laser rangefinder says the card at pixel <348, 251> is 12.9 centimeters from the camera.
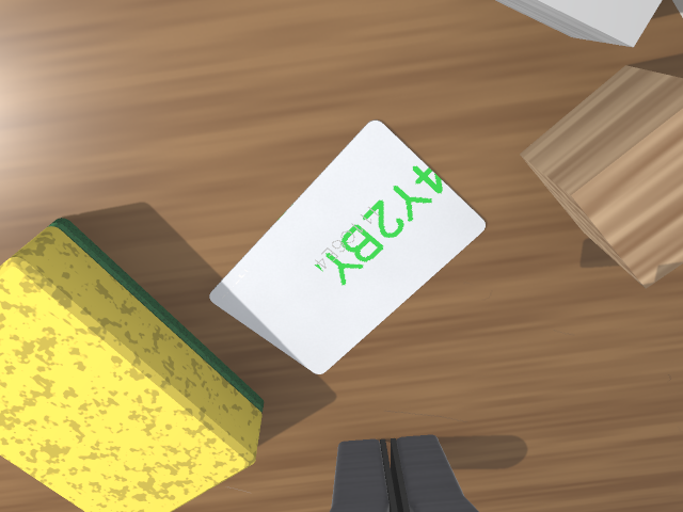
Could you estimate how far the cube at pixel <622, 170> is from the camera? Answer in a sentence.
The camera is 9.3 centimeters from the cube at pixel <622, 170>.
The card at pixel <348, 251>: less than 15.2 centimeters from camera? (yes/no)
Yes.
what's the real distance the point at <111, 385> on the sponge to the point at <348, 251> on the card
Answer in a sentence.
It comes to 6.3 centimeters.
